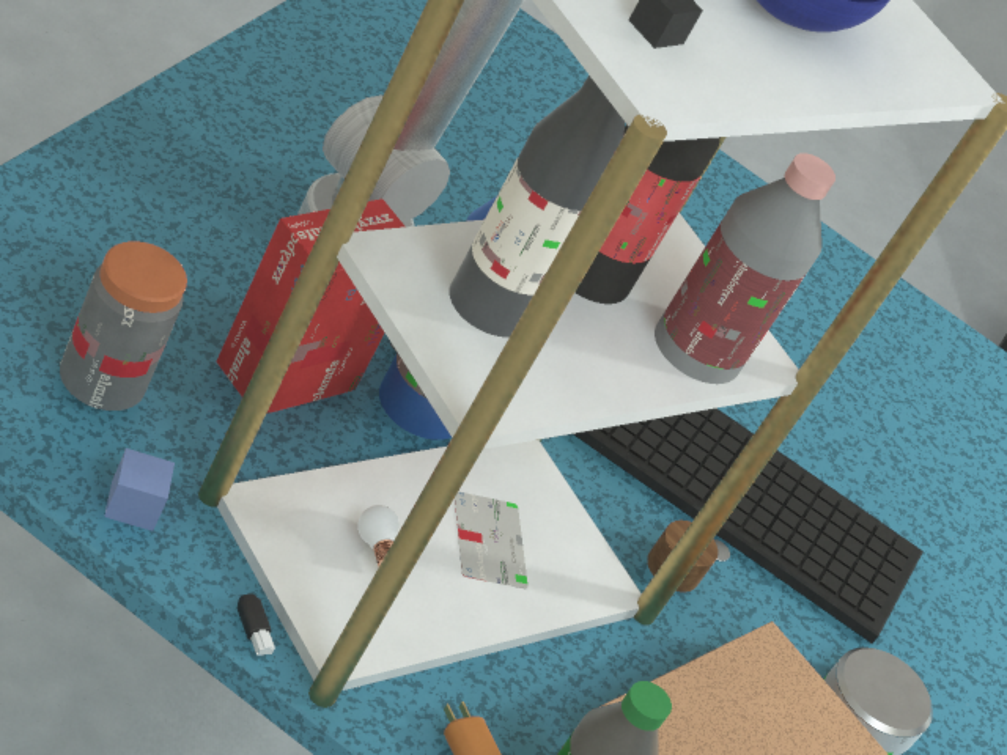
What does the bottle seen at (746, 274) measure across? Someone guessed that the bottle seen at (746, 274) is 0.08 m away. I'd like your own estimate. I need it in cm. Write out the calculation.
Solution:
Depth ≈ 140.8 cm
Opposite edges: (709, 239), (793, 292)
Size in the image = √((793 − 709)² + (292 − 239)²) = 99 px
Focal length ≈ 2140 px
Physical size = depth × size in the image ÷ focal length = 140.8 × 99 ÷ 2140 = 6.5 cm
